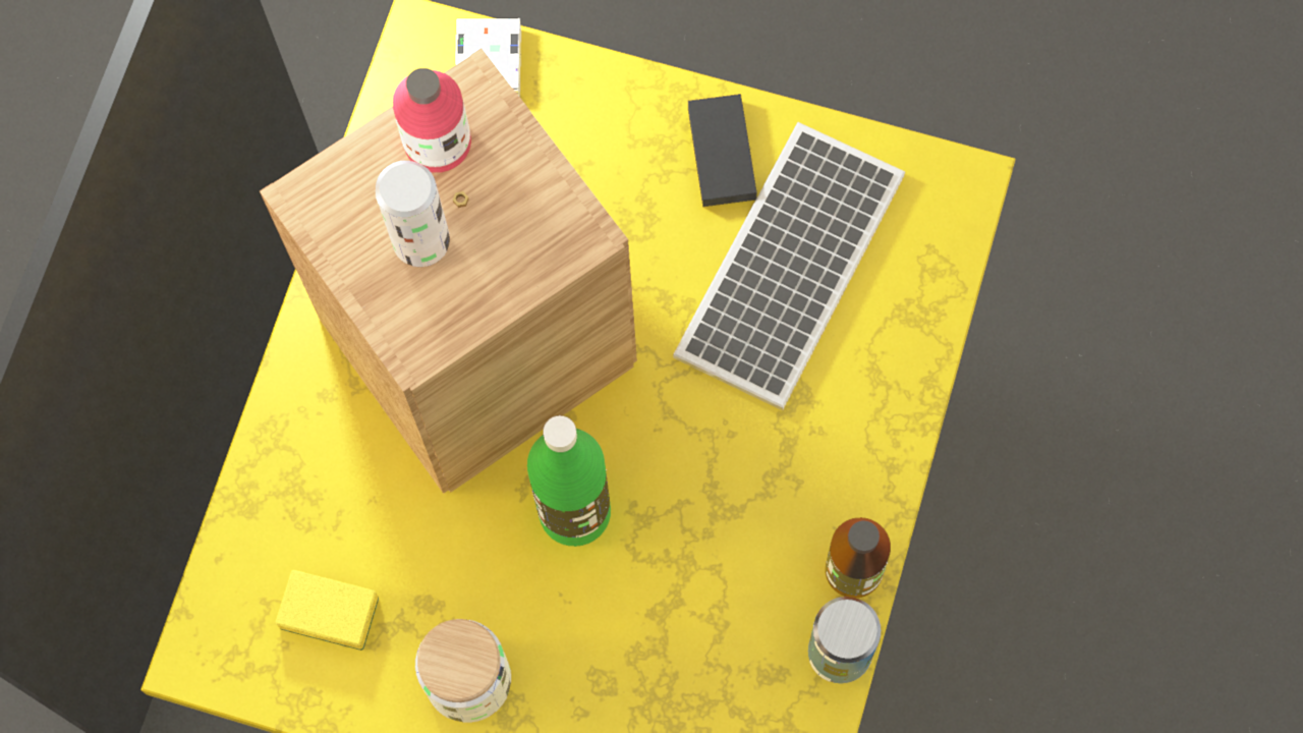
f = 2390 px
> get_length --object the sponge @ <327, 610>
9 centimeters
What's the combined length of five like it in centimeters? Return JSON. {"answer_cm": 45}
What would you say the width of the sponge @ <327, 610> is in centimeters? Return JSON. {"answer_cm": 6}
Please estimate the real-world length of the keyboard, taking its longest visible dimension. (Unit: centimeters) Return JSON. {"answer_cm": 29}
